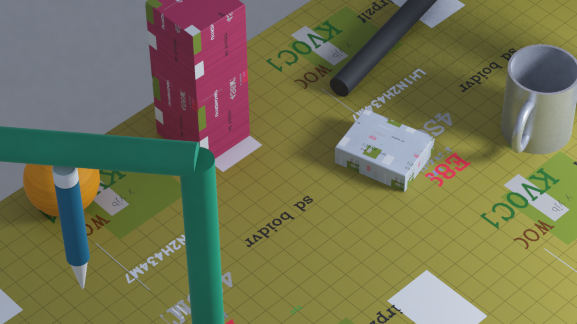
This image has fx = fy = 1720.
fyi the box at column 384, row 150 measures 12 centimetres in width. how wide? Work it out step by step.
Actual size ≈ 12.0 cm (from the question)
So the width is 12.0 cm.
